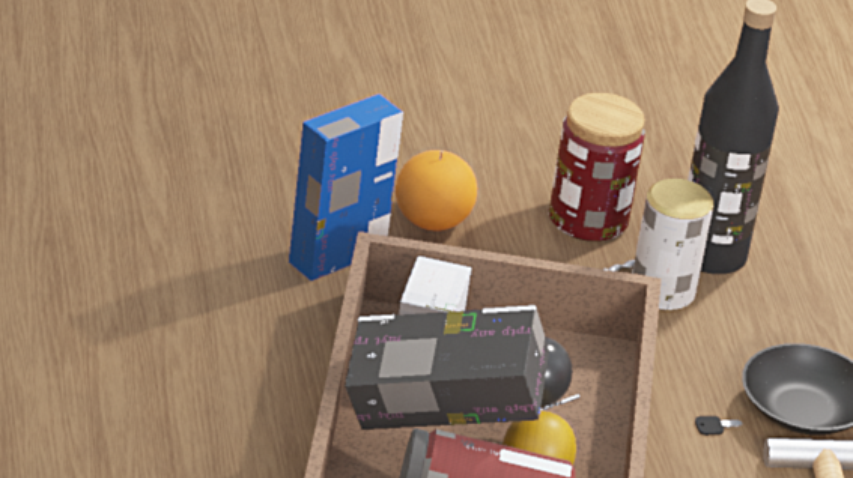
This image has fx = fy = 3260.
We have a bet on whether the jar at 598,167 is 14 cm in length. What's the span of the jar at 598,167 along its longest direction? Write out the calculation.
Distance ~ 333.3 cm
Opposite edges: (585, 240), (609, 93)
Span in the image = sqrt((609 - 585)**2 + (240 - 93)**2) = 149 px
Physical span = distance * span in the image / focal length = 333.3 * 149 / 3260 = 15.2 cm
